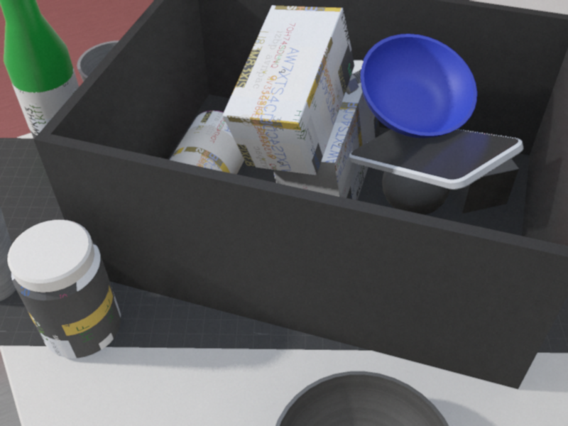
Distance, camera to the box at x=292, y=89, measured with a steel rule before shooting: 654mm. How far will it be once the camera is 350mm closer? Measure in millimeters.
304mm
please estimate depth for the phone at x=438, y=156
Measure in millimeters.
663mm
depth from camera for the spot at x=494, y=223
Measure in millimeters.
811mm
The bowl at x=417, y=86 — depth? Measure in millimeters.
753mm
